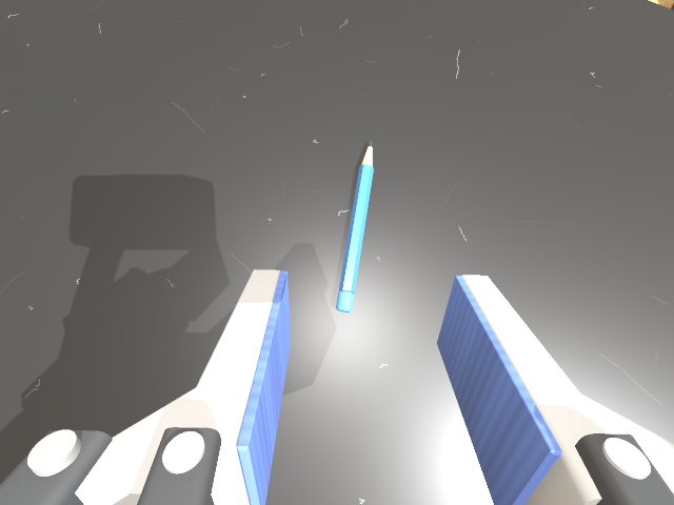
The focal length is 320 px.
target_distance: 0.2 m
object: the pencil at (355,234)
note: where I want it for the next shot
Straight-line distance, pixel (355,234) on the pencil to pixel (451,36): 0.155 m.
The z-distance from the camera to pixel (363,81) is 0.204 m.
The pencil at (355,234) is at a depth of 0.166 m.
